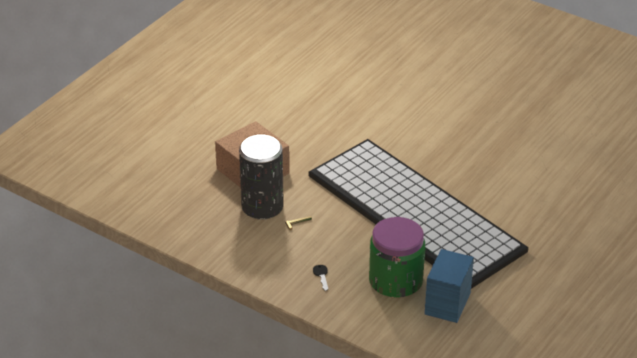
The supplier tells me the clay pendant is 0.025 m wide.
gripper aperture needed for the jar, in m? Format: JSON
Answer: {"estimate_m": 0.08}
